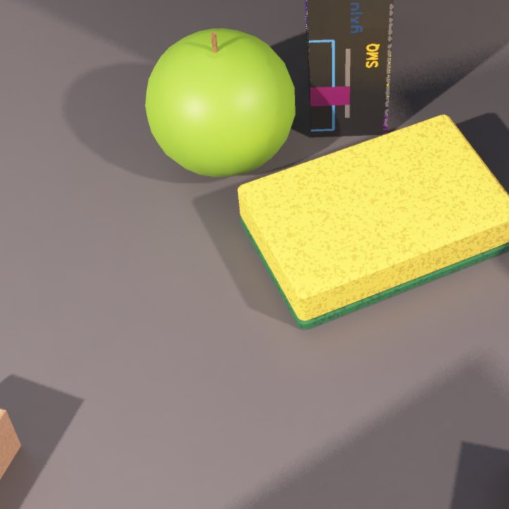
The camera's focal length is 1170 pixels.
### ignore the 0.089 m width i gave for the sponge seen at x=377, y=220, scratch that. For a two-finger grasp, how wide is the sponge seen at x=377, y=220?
I'd put it at 0.074 m.

